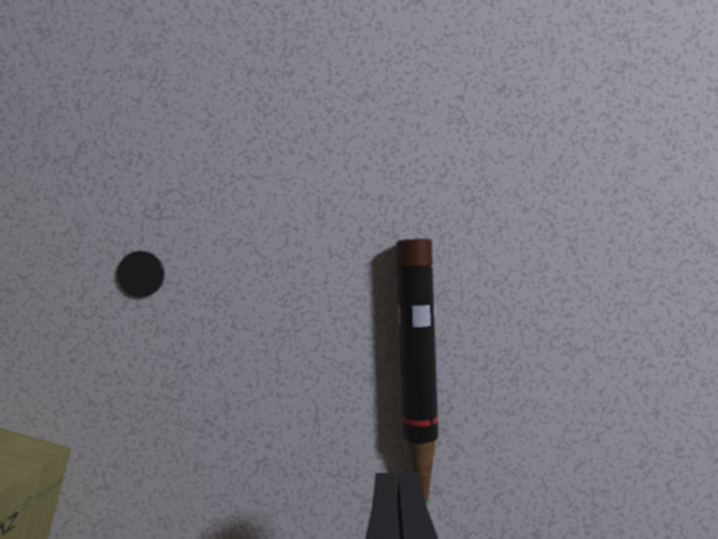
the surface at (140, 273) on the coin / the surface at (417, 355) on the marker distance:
12.8 cm.
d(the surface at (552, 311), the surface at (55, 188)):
23.2 cm.
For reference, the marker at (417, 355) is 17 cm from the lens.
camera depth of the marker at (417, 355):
17 cm.
